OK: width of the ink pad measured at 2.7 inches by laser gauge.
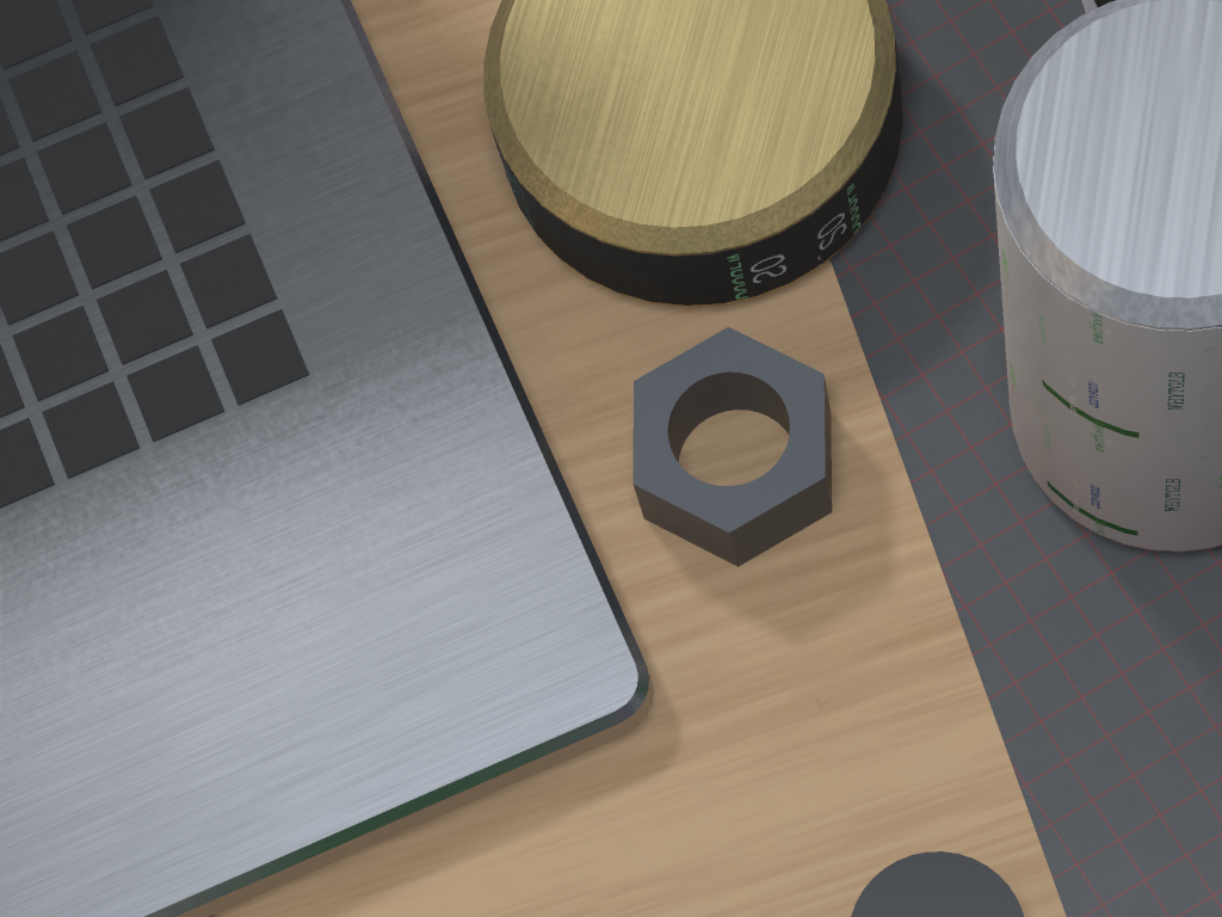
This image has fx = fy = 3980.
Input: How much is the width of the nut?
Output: Somewhere near 1.6 inches.
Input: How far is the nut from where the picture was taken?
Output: It's roughly 31.9 inches from the lens.
